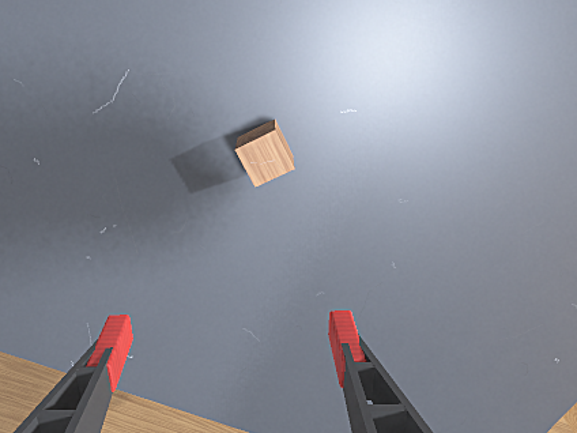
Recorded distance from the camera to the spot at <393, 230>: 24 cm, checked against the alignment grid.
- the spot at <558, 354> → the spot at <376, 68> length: 18.8 cm
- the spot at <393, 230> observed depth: 24 cm
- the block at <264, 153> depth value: 20.2 cm
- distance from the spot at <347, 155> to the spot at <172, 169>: 8.1 cm
